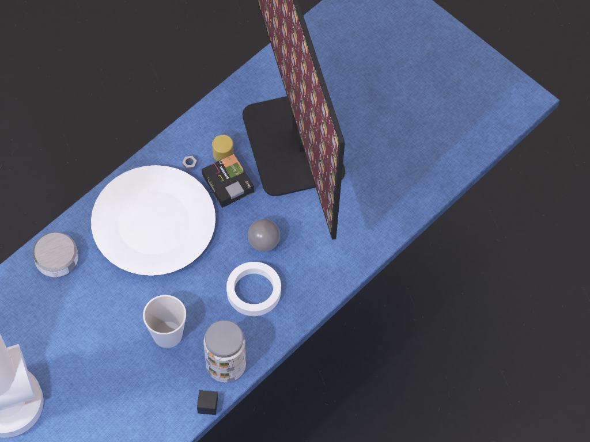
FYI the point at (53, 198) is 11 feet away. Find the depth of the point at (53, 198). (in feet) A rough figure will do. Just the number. 11
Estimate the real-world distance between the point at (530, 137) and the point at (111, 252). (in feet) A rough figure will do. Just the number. 4
